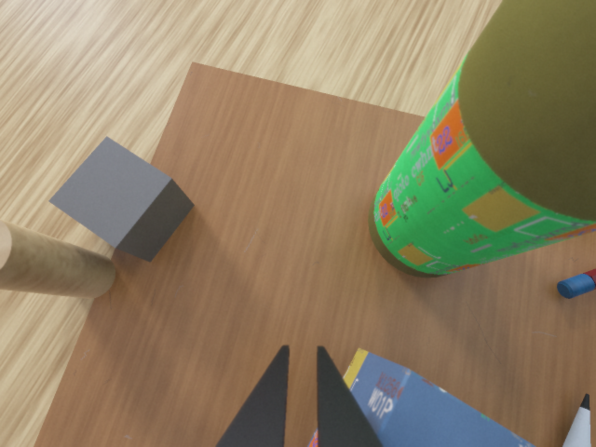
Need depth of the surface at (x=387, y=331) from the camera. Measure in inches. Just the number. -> 6.8
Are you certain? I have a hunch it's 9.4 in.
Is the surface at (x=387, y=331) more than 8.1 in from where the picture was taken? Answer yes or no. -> no
